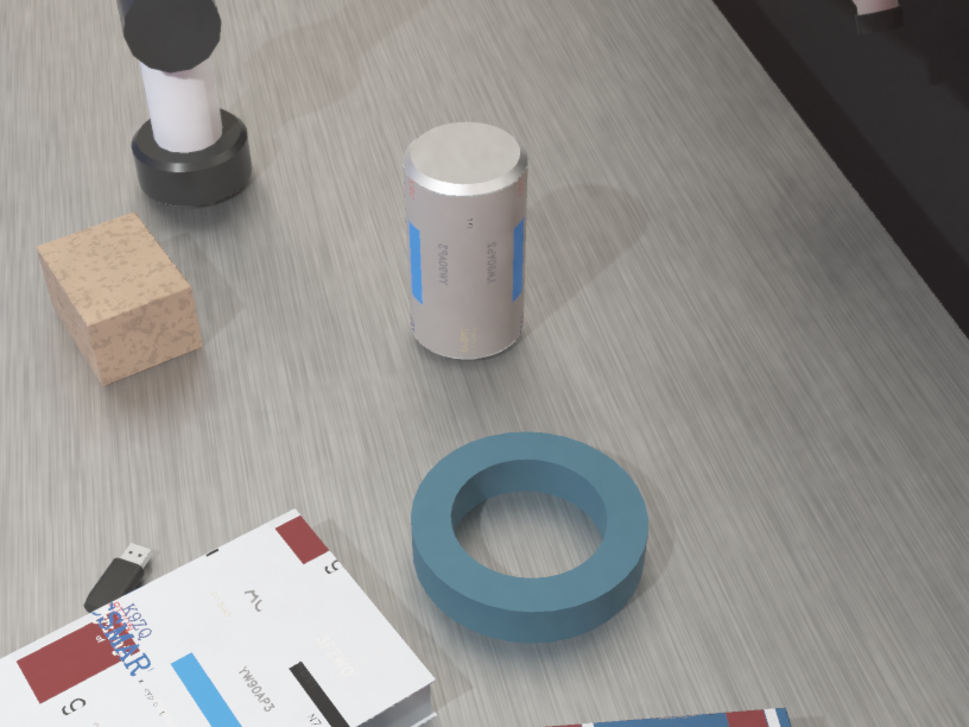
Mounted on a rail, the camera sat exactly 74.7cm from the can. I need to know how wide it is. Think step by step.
Distance ≈ 74.7 cm (given)
Edge pixels: (406, 241), (525, 241)
Apparent span = 525 - 406 = 119 px
Focal length ≈ 1380 px
True span = distance * apparent span / focal length = 74.7 * 119 / 1380 = 6.4 cm
